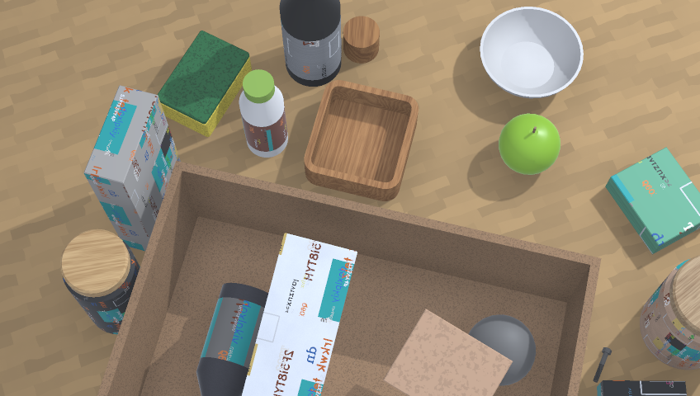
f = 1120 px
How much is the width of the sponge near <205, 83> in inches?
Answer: ~2.7 inches.
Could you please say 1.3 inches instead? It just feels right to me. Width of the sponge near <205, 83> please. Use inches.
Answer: ~2.7 inches.
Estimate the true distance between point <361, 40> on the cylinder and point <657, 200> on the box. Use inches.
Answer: ~13.7 inches.
